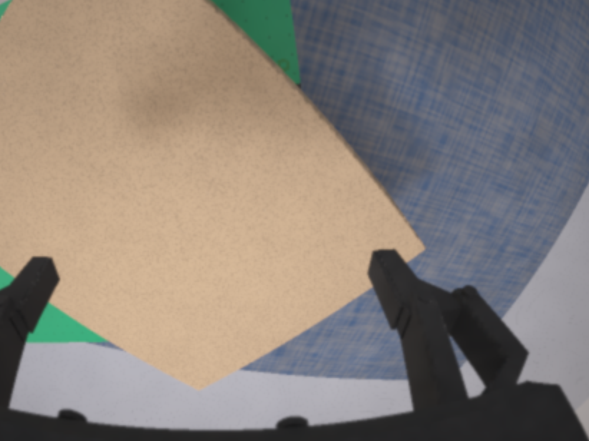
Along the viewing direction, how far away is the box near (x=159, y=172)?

15.7cm

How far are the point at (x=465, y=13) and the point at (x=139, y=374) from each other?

178.9cm

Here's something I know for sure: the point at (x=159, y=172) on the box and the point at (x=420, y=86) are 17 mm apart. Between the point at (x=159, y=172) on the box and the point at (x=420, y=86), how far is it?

That 17 mm doesn't fit this picture. I'd estimate 17.3cm.

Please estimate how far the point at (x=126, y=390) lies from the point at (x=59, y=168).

184.8cm

